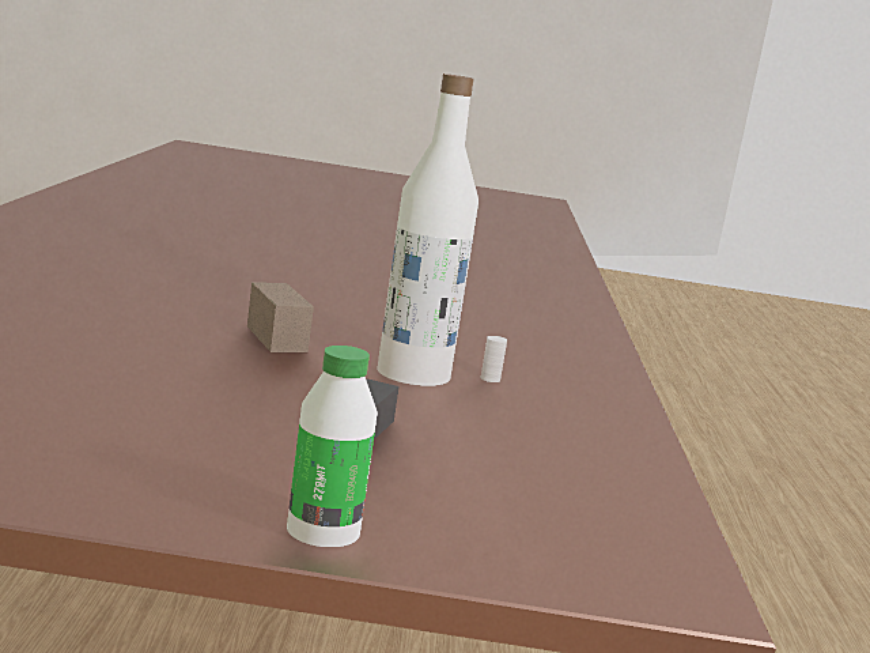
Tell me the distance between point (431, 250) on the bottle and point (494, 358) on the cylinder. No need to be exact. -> roughly 6 in
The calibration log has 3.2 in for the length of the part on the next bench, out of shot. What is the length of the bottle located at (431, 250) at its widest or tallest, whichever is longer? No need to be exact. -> roughly 12 in
